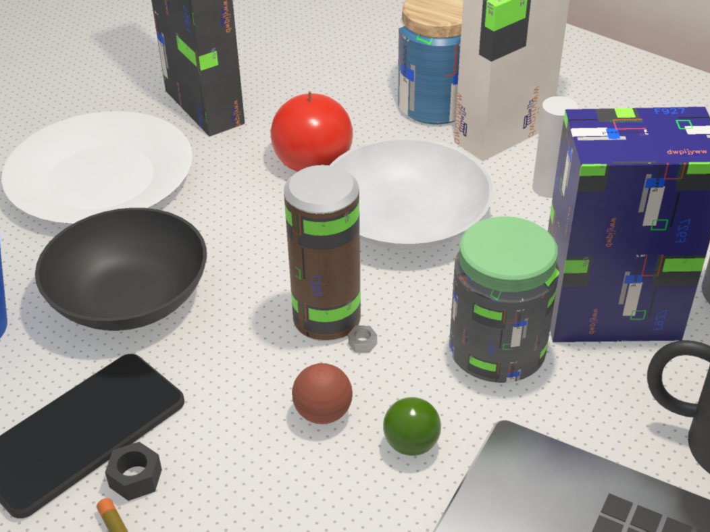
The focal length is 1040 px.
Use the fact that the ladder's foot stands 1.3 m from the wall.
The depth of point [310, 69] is 1.095 m.
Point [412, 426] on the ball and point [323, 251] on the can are 0.138 m apart.
